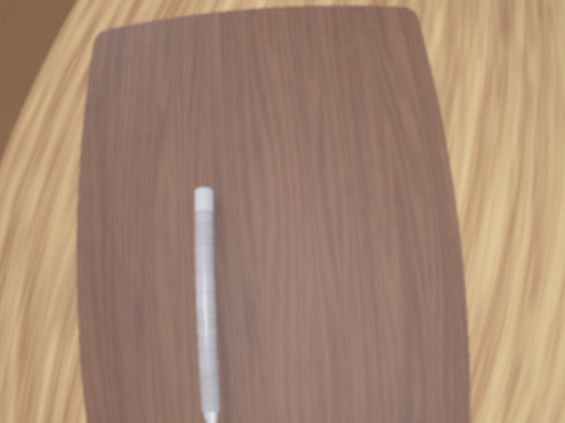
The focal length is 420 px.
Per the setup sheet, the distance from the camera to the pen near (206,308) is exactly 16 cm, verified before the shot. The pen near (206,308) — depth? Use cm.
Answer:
16 cm
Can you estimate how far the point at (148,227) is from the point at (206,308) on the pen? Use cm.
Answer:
Around 4 cm
